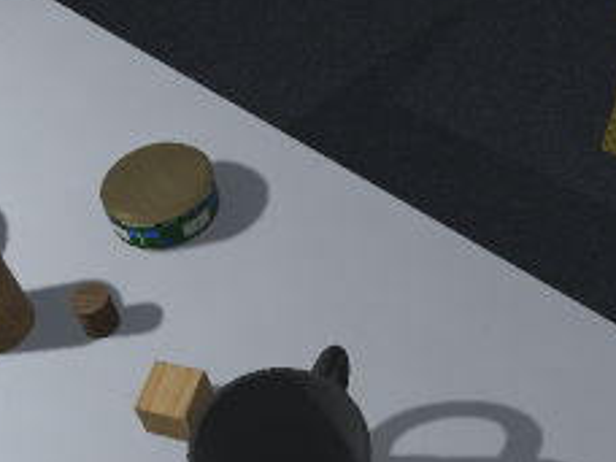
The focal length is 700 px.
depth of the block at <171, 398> 37.8 cm.
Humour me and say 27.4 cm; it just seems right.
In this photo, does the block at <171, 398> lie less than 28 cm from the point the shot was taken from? No.
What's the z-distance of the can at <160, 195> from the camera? 49 cm.
